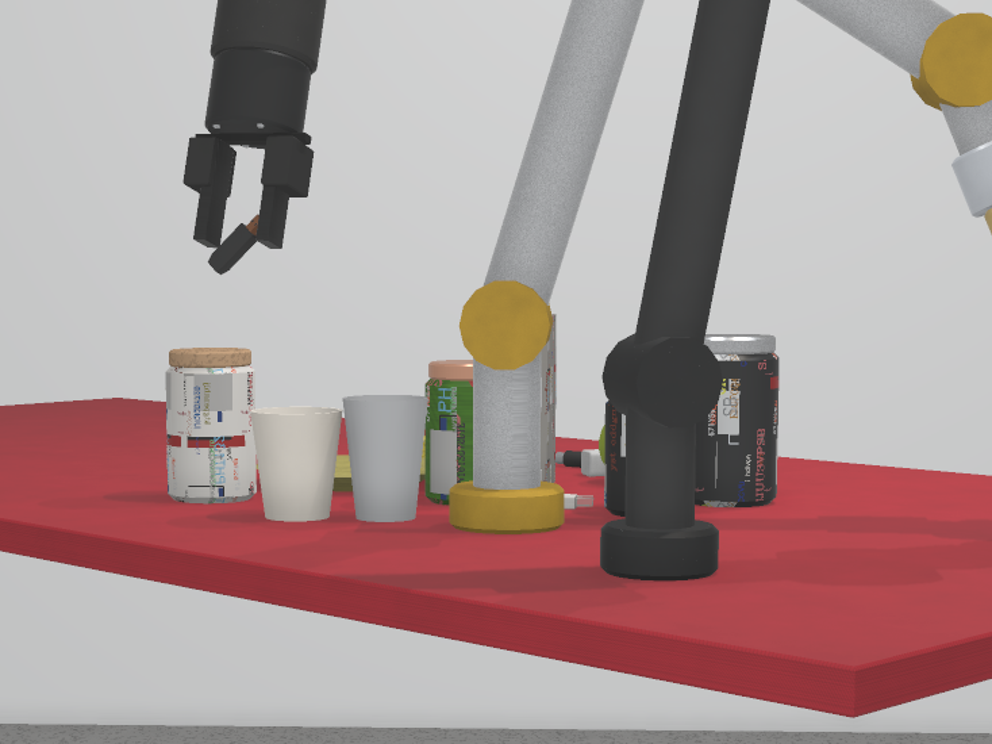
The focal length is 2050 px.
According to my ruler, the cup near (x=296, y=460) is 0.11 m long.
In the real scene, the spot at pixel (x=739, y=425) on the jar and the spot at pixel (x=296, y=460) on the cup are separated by 0.45 m, point to point.
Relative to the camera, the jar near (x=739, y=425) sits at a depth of 2.05 m.
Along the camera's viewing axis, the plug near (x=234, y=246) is 1.56 m out.
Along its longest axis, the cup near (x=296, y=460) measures 0.11 m.
